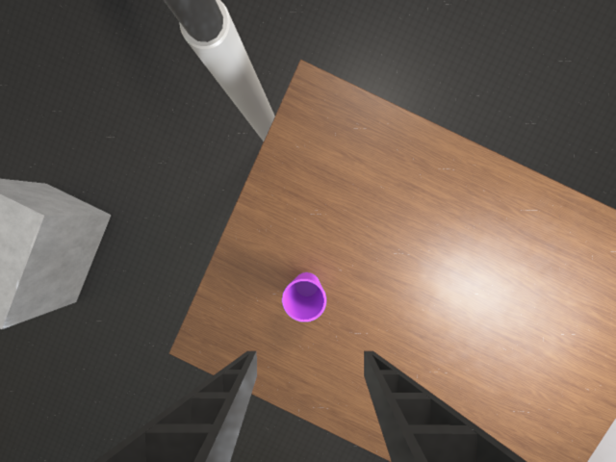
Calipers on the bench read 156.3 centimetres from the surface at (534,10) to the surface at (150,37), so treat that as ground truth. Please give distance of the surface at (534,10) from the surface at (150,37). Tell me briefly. Straight-line distance, the surface at (534,10) to the surface at (150,37): 156.3 centimetres.
